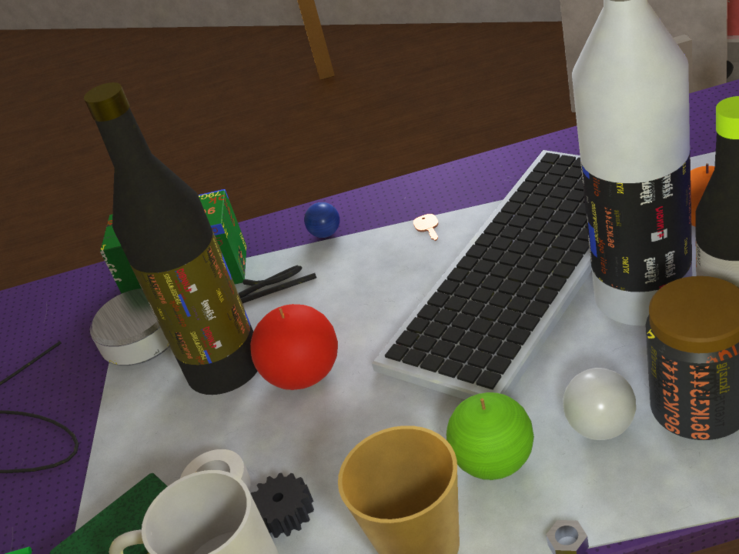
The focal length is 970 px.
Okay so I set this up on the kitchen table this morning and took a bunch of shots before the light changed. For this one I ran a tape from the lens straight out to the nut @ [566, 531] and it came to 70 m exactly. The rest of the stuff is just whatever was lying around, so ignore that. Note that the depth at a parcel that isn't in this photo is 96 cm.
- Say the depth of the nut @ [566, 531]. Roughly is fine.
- That 70 m doesn't fit this picture. I'd estimate 70 cm.
